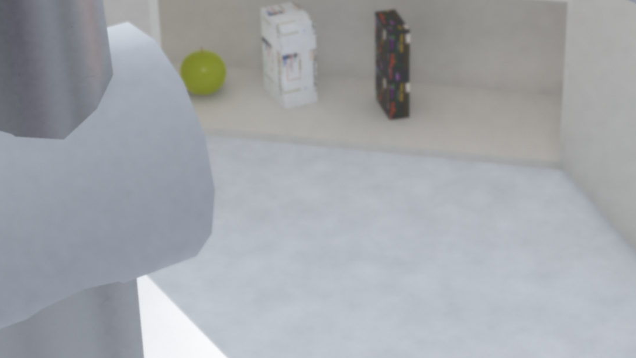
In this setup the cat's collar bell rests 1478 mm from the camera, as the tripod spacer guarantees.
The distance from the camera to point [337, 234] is 2526 mm.
